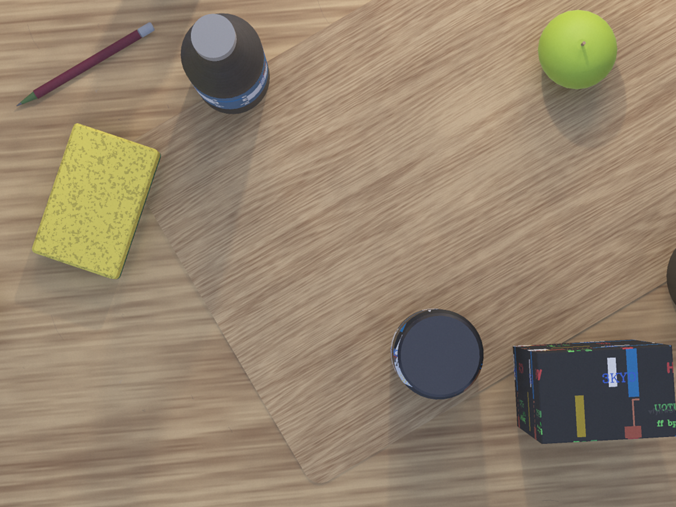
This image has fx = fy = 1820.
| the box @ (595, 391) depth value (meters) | 1.28 |
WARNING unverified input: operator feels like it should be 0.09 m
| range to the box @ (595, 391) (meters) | 1.28 |
